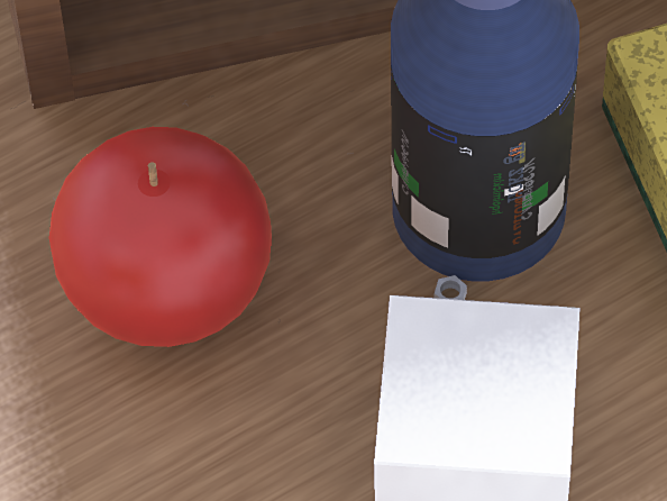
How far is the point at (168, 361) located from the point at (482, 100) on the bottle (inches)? 5.9 inches
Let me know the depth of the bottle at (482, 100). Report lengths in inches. 39.6 inches
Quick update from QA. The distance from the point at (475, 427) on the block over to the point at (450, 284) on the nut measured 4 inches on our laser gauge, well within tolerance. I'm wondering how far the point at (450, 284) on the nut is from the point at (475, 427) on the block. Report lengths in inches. 4 inches
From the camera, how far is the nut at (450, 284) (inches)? 43.5 inches
